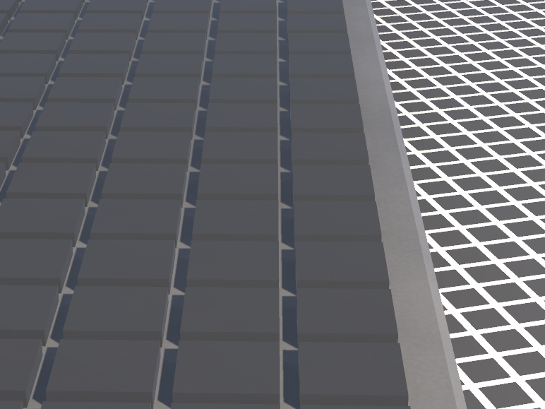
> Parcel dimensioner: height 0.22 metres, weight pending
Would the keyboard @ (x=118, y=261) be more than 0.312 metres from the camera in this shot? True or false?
False.
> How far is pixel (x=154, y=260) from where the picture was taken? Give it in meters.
0.253
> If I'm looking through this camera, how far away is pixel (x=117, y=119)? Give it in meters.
0.329
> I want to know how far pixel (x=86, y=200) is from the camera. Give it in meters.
0.282
